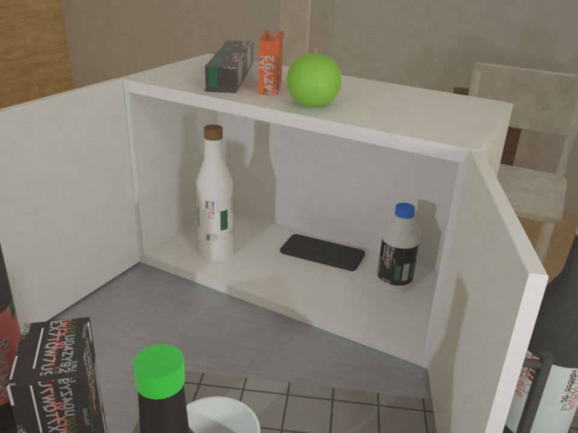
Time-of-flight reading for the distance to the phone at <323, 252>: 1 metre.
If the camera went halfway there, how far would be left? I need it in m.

0.5 metres

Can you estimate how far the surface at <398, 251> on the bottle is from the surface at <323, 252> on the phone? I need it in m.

0.17 metres

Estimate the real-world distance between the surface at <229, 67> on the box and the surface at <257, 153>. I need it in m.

0.29 metres

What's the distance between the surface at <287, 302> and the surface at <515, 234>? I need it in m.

0.47 metres

